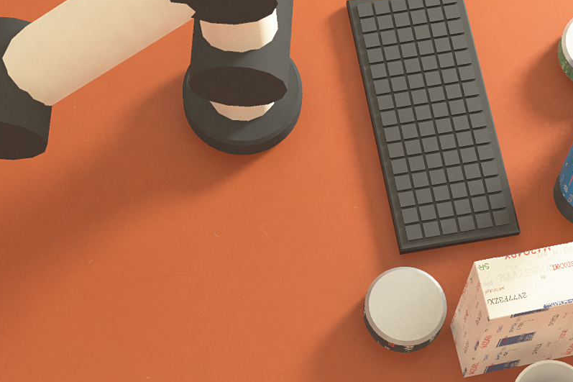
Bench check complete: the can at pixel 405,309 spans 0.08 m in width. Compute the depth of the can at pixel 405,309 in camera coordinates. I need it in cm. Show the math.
Physical span = 8.0 cm (as stated)
Edges: (365, 296), (443, 322)
Span in the image = √((443 - 365)² + (322 - 296)²) = 82 px
Focal length ≈ 1730 px
Depth = focal length · physical span / span in the image = 1730 · 8.0 / 82 = 168.8 cm
